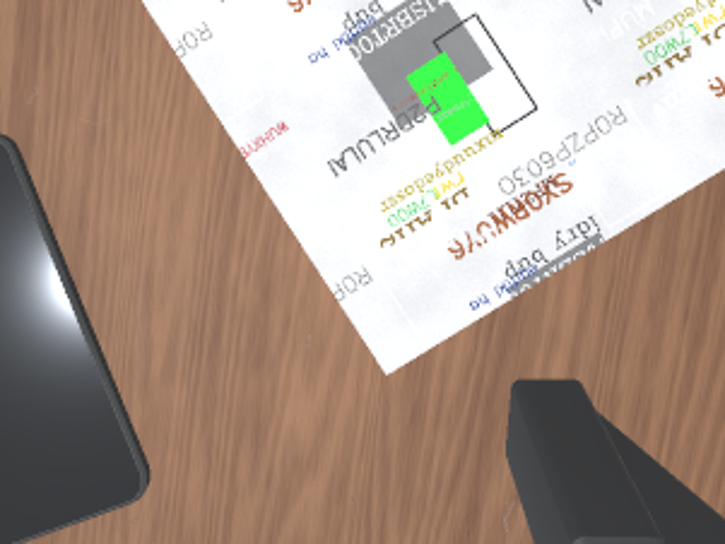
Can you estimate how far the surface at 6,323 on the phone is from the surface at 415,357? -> 16.3cm
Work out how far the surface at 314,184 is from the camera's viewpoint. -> 32.2cm
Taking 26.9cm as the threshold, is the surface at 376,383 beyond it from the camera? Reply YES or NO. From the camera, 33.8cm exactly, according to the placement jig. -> YES
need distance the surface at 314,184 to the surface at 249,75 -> 4.9cm
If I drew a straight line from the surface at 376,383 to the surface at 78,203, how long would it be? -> 13.9cm
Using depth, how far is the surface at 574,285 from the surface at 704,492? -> 9.4cm
